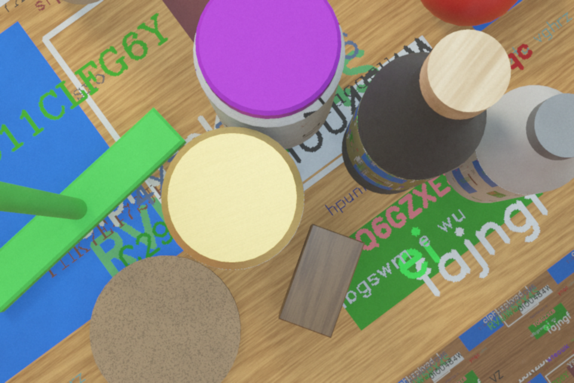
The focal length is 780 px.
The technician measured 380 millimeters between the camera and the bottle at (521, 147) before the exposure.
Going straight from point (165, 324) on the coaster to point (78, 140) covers 131 millimeters.
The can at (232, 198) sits 396 millimeters from the camera.
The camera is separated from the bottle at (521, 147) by 380 millimeters.
